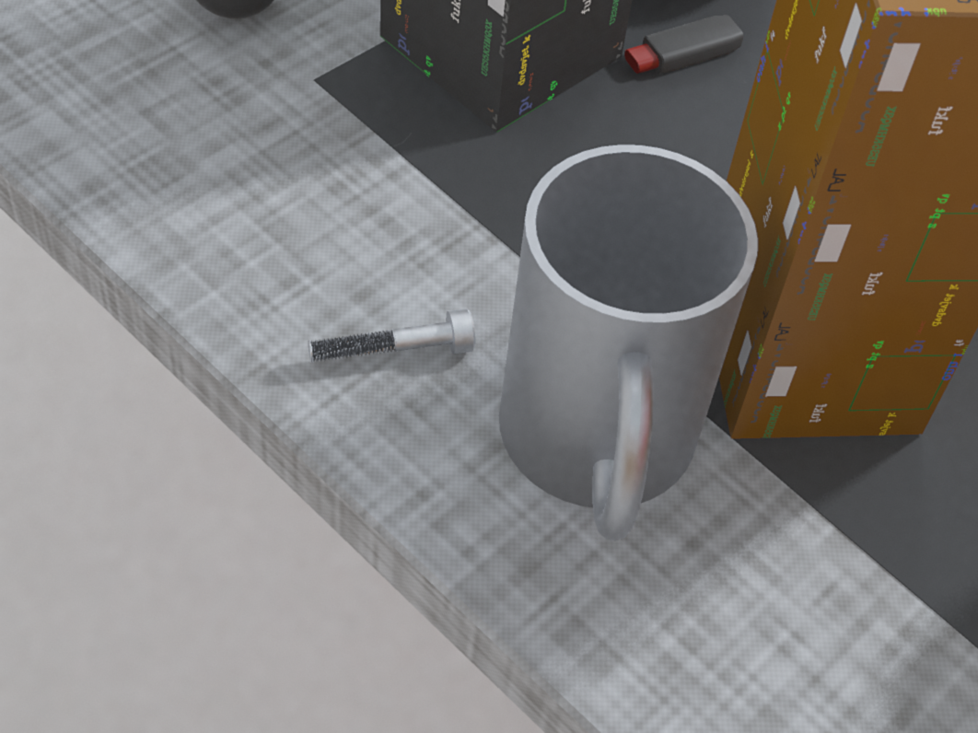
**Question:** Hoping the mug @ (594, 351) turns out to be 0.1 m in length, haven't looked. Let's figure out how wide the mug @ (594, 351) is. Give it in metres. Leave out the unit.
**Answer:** 0.07

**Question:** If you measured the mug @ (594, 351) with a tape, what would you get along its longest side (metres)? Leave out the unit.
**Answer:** 0.12

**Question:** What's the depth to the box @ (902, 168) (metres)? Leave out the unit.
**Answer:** 0.44

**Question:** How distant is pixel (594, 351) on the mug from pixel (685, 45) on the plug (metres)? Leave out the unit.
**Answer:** 0.23

